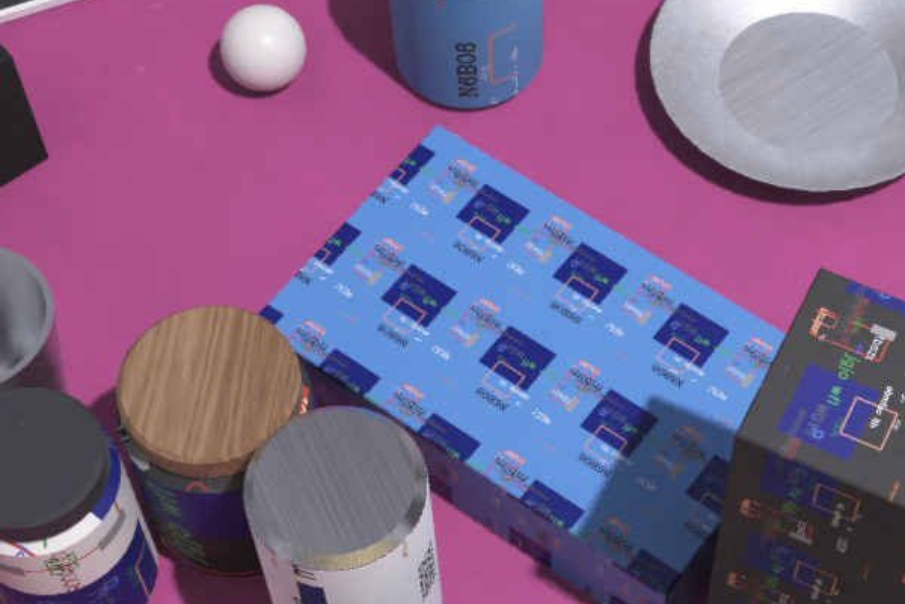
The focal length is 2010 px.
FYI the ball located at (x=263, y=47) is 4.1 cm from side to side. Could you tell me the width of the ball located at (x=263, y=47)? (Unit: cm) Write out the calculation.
Real span ≈ 4.1 cm (from the question)
So the width is 4.1 cm.
